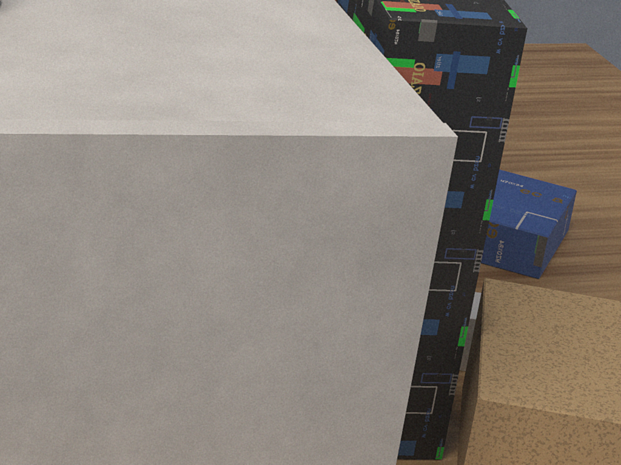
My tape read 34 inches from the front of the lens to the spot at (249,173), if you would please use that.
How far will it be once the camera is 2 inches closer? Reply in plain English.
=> It works out to 32 inches.
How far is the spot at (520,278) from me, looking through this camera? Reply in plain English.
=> 50.7 inches.
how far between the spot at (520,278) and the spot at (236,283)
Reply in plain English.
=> I get 16.9 inches.
